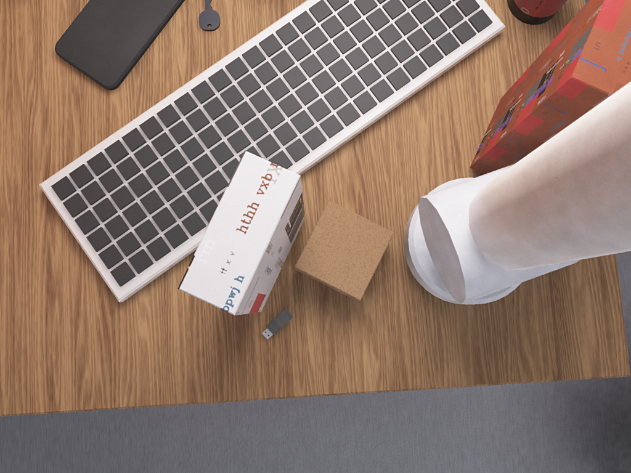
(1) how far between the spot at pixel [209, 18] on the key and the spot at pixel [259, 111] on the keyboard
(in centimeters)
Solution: 11 centimeters
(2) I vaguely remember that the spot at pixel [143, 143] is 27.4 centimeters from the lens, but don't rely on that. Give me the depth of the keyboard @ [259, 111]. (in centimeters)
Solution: 53.7 centimeters
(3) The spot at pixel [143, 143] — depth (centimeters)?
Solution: 53.6 centimeters
